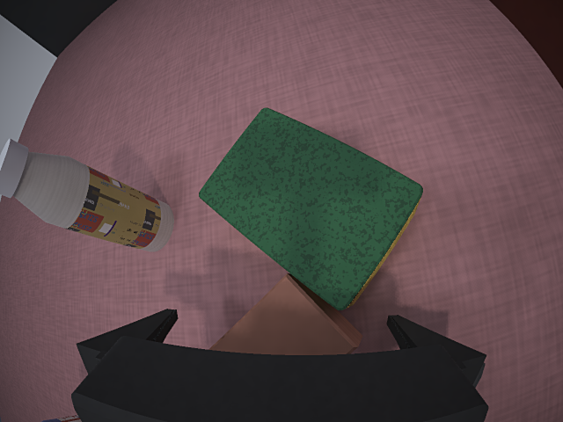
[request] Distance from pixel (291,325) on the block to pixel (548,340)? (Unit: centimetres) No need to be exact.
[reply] 15cm
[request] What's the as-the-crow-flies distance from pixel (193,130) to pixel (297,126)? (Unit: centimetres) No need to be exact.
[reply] 12cm
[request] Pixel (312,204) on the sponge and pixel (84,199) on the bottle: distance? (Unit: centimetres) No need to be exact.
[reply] 13cm
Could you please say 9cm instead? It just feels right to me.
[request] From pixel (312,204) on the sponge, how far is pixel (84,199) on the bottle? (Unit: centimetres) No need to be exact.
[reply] 13cm
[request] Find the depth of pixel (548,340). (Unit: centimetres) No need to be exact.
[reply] 9cm
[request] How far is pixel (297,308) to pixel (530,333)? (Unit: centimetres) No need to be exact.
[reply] 14cm
